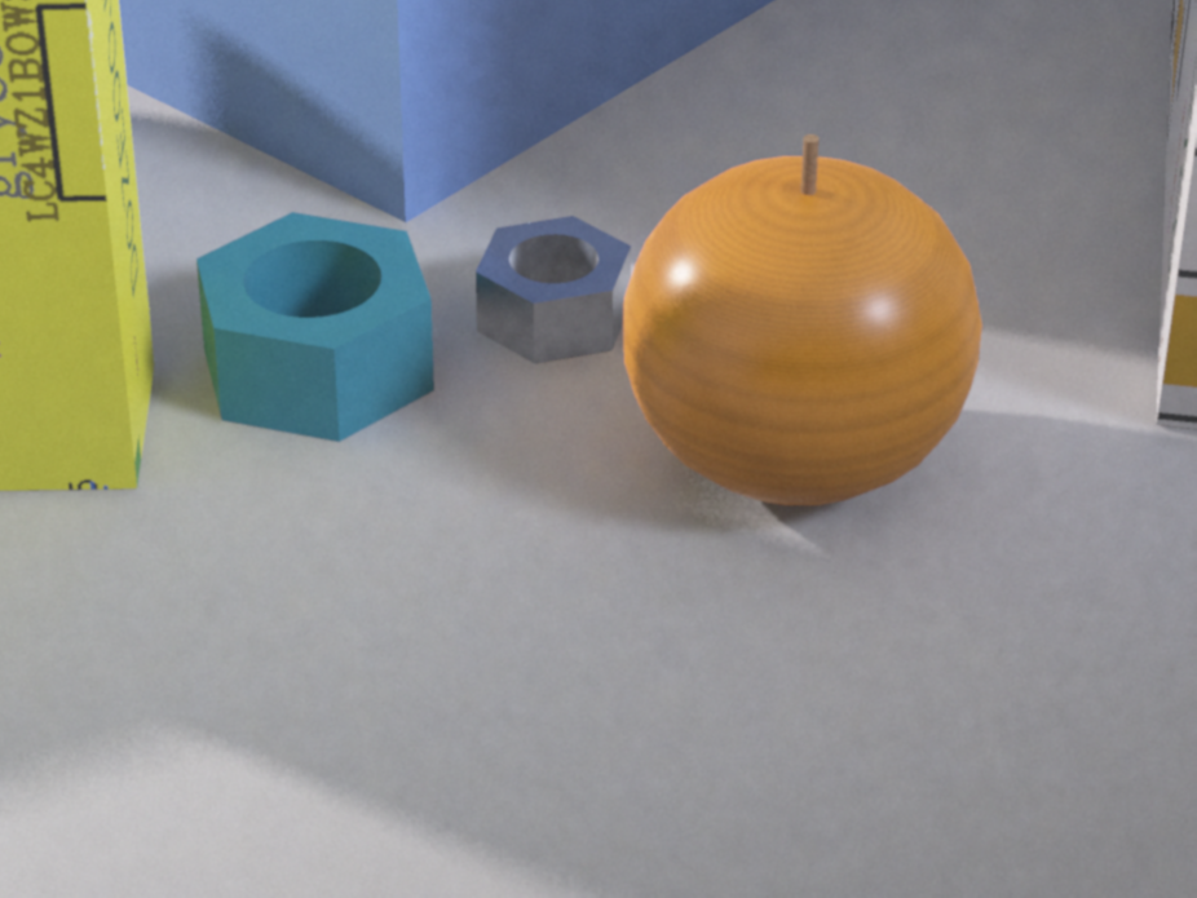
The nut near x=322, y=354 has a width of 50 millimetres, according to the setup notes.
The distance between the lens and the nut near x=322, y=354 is 677 millimetres.
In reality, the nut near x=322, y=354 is 50 millimetres wide.
